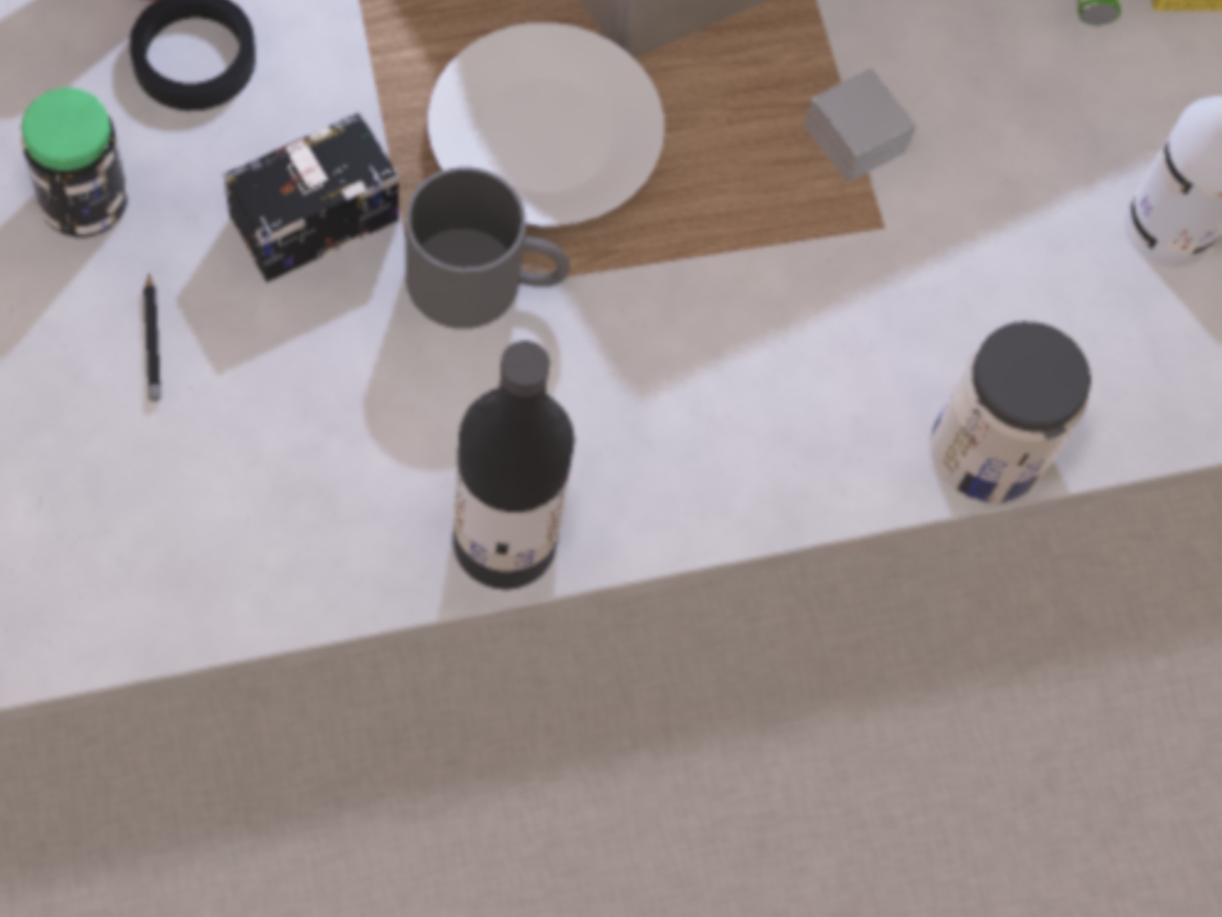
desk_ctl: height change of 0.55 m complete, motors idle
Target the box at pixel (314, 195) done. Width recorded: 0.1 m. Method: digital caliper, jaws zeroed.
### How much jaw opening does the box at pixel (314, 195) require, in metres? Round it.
0.1 m

